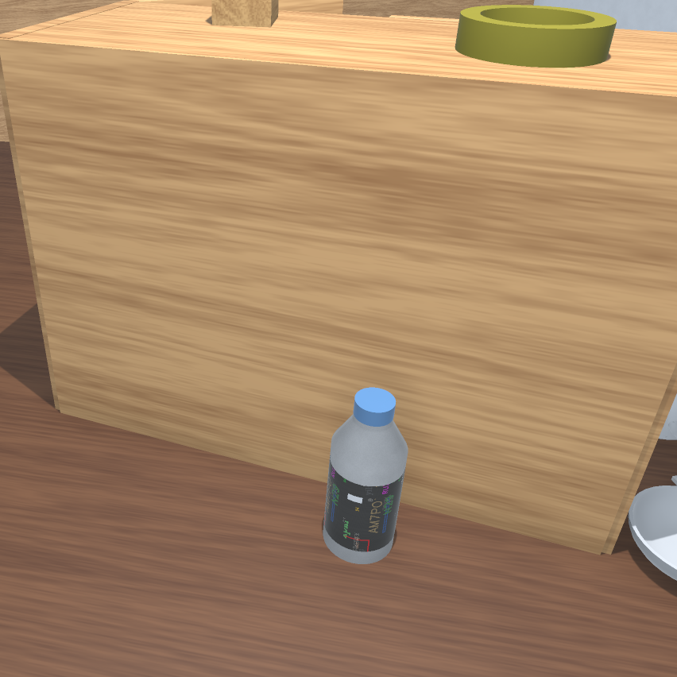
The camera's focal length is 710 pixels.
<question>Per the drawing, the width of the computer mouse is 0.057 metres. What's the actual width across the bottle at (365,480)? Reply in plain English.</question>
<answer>Close to 0.056 metres.</answer>
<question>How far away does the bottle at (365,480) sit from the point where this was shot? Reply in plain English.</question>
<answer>I'd estimate 0.525 metres.</answer>
